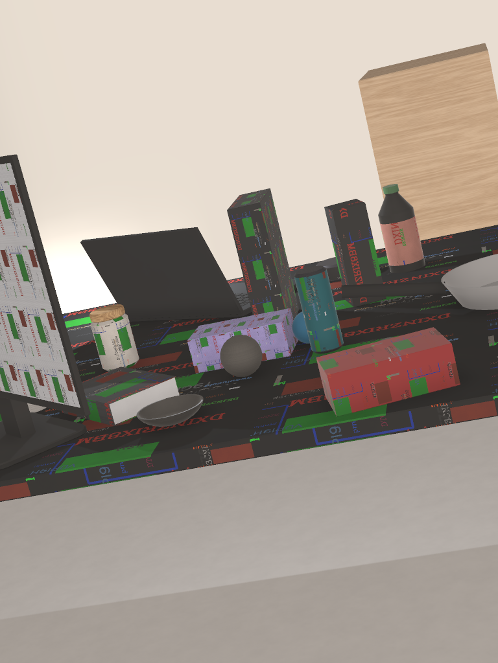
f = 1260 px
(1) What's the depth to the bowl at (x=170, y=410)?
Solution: Roughly 1.89 m.
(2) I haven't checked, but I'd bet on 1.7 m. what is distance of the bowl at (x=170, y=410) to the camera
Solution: Roughly 1.89 m.
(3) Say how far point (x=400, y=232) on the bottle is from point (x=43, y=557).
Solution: Roughly 2.09 m.
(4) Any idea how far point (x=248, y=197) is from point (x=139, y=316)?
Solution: Roughly 0.45 m.
